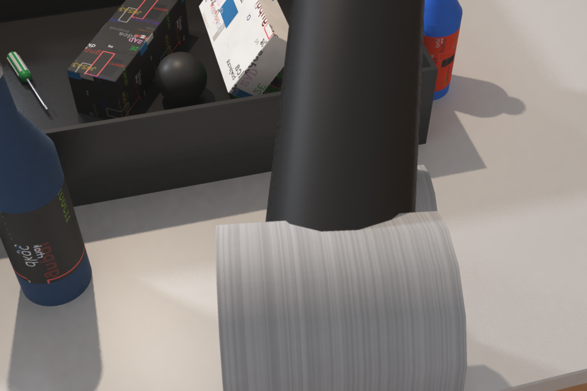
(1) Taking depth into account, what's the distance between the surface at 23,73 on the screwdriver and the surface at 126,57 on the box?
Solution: 166 millimeters.
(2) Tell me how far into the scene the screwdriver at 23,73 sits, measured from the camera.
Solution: 1110 millimeters.
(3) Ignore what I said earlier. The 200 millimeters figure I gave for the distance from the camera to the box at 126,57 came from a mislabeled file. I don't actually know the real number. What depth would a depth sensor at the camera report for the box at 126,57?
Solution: 1044 millimeters.
